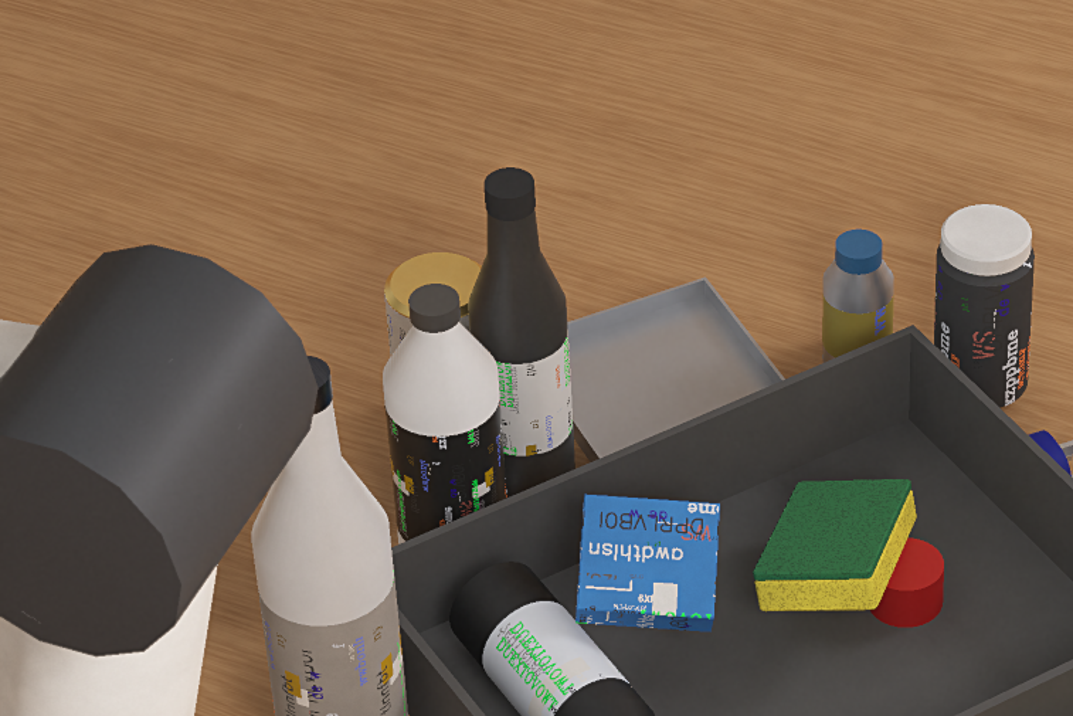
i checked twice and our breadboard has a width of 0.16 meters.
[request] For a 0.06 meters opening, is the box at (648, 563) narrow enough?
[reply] No
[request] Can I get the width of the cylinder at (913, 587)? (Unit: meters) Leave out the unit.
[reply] 0.04
